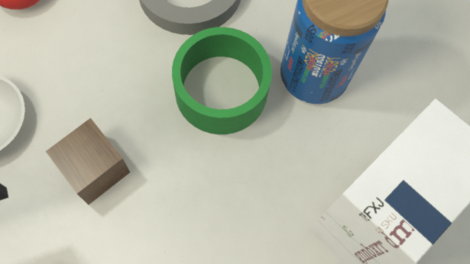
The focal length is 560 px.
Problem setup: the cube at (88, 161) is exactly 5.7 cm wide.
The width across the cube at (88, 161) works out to 5.7 cm.
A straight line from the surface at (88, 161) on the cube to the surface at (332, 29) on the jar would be 27.3 cm long.
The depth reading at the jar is 48.9 cm.
